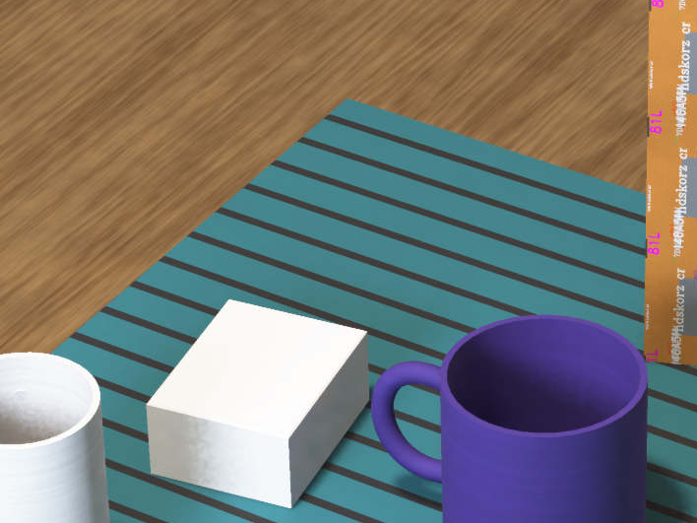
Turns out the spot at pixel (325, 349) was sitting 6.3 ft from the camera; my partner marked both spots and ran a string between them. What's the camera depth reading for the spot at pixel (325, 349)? 6.3 ft
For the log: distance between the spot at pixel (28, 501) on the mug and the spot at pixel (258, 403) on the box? Approx. 0.5 ft
